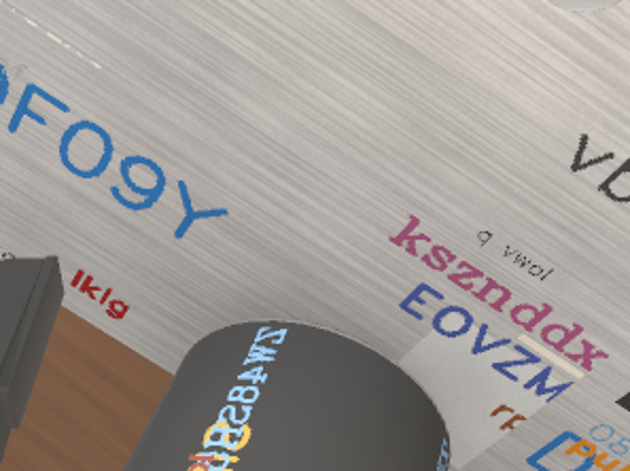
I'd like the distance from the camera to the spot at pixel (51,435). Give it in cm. around 31.4 cm
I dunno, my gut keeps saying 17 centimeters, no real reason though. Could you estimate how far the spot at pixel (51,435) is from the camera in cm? around 31.4 cm
